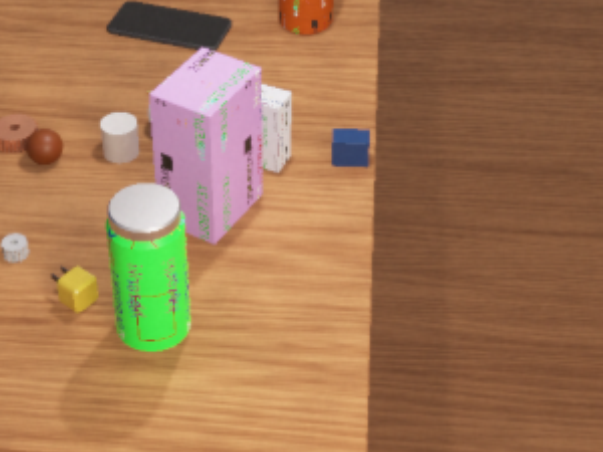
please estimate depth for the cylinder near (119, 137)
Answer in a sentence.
Along the camera's viewing axis, the cylinder near (119, 137) is 1.45 m out.
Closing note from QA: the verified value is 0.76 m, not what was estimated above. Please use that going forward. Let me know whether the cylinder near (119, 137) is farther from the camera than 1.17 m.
No
